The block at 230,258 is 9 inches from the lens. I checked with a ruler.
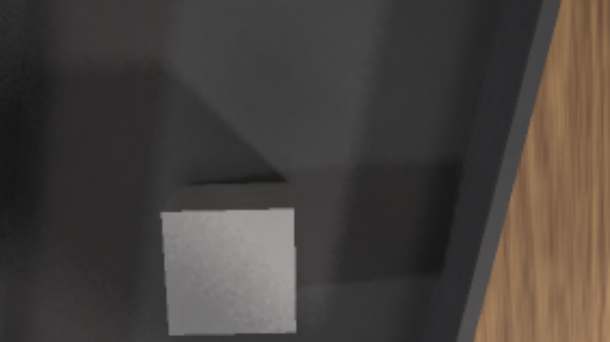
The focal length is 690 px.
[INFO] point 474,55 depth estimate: 10 inches
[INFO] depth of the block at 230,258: 9 inches
